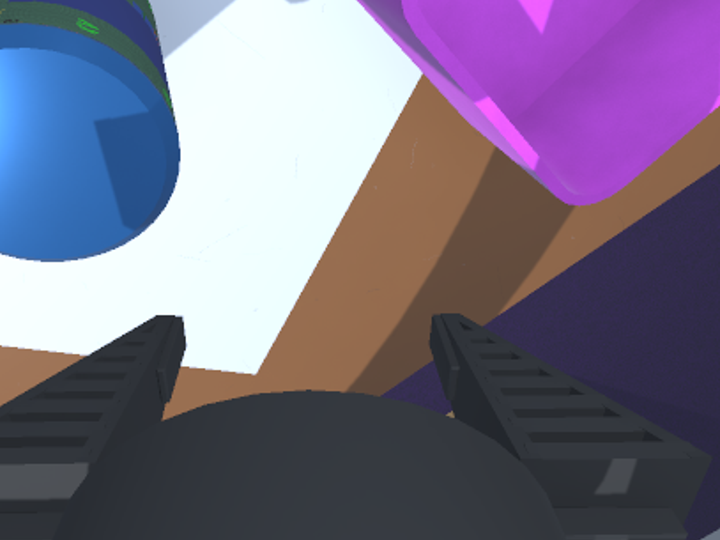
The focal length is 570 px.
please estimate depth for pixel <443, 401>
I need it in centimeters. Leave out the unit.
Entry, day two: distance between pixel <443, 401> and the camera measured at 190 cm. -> 190
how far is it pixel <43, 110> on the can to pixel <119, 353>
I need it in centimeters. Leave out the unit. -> 5.9
